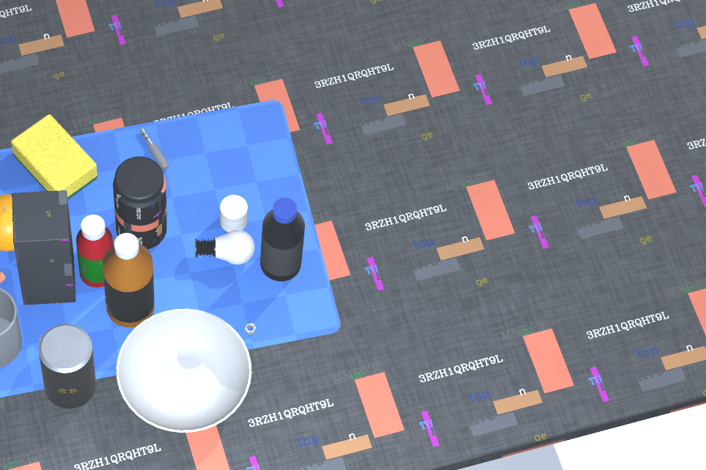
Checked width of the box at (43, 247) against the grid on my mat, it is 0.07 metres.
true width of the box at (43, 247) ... 0.07 metres
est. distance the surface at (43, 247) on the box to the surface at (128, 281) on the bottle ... 0.11 metres
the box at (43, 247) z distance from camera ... 2.68 metres
